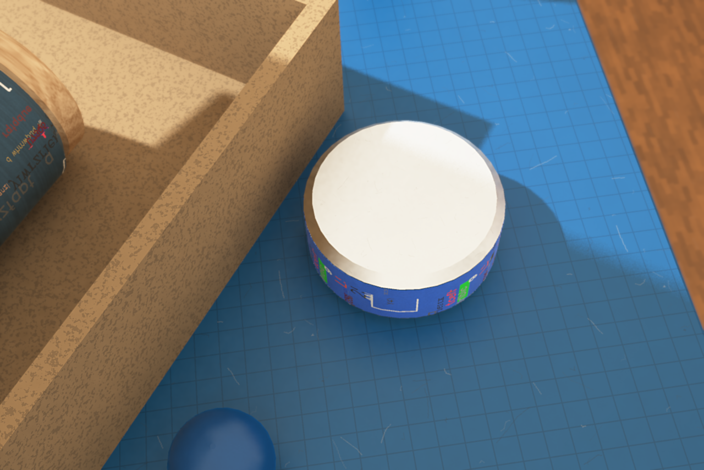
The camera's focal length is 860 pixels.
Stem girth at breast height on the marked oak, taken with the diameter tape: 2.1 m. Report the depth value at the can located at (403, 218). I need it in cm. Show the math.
Actual size ≈ 8.2 cm
Edge pixels: (304, 219), (504, 219)
Size in pixels = 504 - 304 = 200 px
Distance = focal length · actual size / size in pixels = 860 · 8.2 / 200 = 35.3 cm
